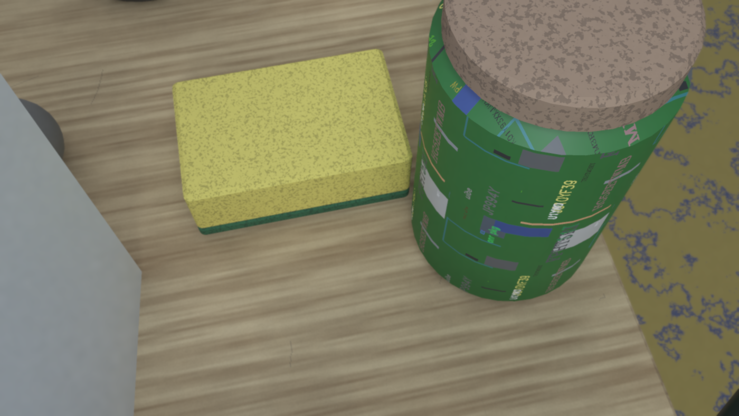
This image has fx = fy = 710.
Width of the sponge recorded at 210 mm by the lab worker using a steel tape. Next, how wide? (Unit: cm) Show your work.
True size ≈ 21.0 cm (from the question)
So the width is 21.0 cm.
